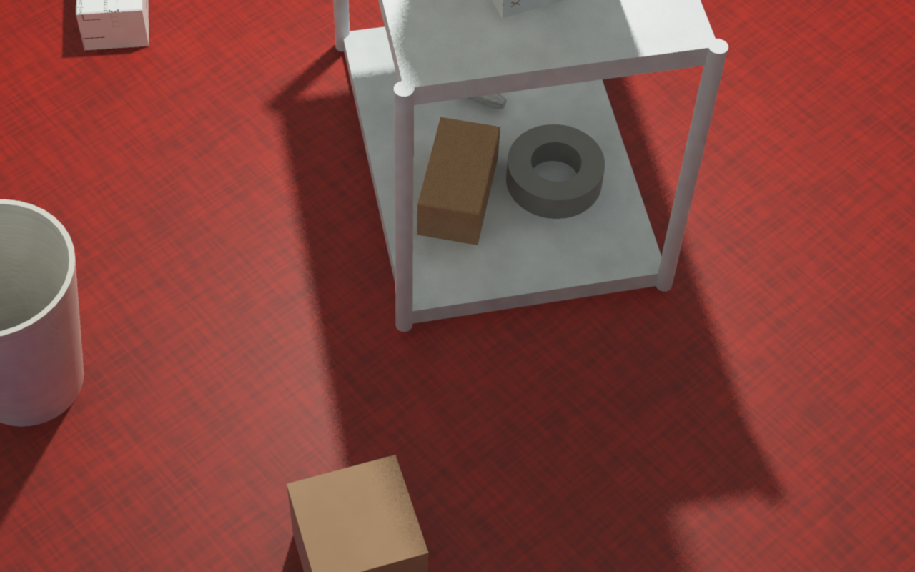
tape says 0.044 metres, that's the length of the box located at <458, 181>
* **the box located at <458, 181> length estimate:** 0.044 metres
